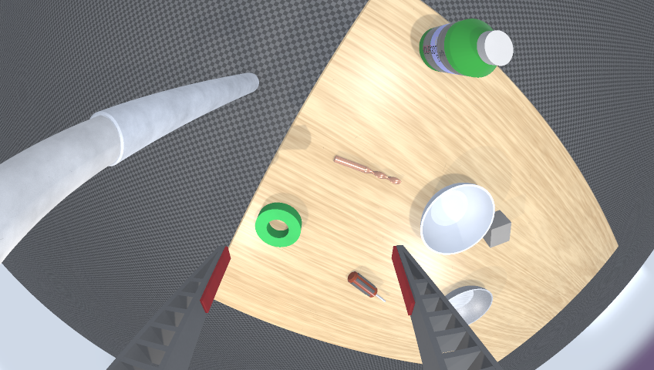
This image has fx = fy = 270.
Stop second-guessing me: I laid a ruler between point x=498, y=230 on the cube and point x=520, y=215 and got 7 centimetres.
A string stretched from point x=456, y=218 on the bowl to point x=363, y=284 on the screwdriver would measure 15 centimetres.
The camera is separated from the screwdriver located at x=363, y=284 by 35 centimetres.
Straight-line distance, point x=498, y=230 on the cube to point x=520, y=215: 7 centimetres.
